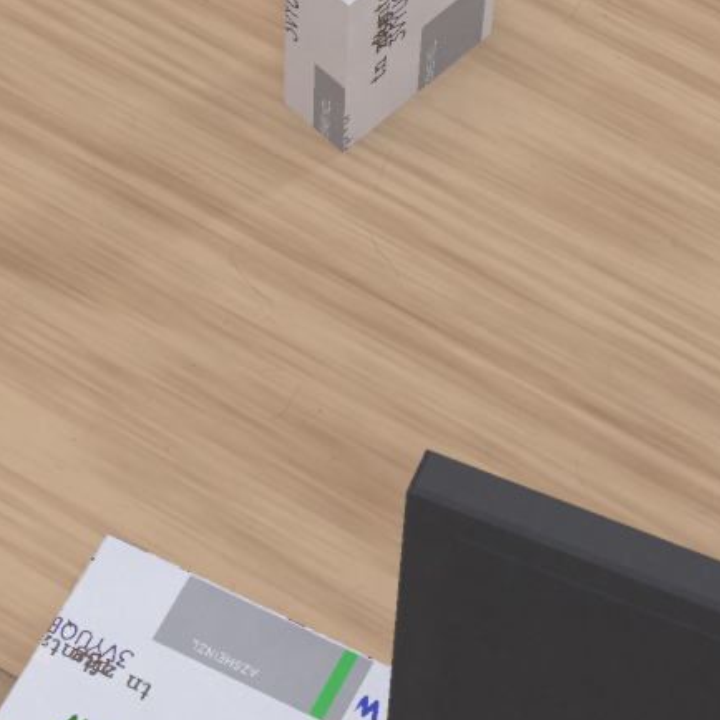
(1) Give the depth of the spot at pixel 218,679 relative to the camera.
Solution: 0.867 m
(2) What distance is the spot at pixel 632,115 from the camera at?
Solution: 1.046 m
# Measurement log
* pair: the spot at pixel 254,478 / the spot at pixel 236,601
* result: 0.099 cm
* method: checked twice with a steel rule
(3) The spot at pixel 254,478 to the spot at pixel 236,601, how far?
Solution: I think there's been a mix-up: it looks like 0.099 m, not 0.099 cm.
